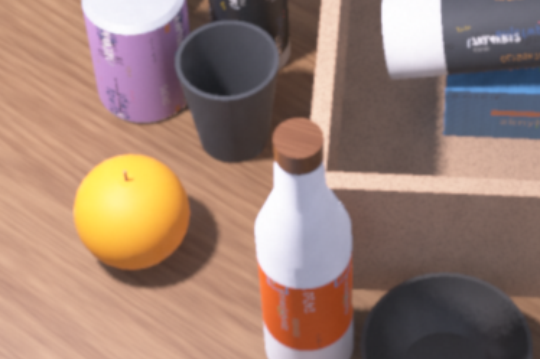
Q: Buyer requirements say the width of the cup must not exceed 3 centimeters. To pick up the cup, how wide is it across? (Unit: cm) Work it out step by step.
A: Depth ≈ 130.2 cm
Edge pixels: (184, 91), (273, 91)
Size in pixels = 273 - 184 = 89 px
Focal length ≈ 1840 px
Physical size = depth * size in pixels / focal length = 130.2 * 89 / 1840 = 6.3 cm
